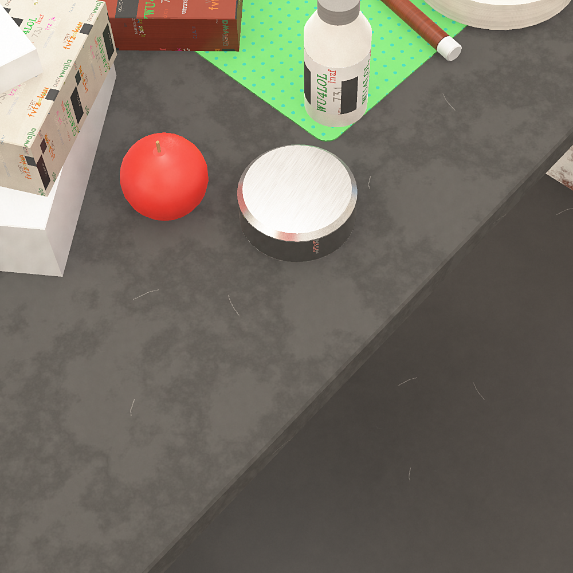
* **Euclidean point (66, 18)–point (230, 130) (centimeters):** 15.5
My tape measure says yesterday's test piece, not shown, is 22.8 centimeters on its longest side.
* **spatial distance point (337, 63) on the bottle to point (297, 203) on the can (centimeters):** 10.7
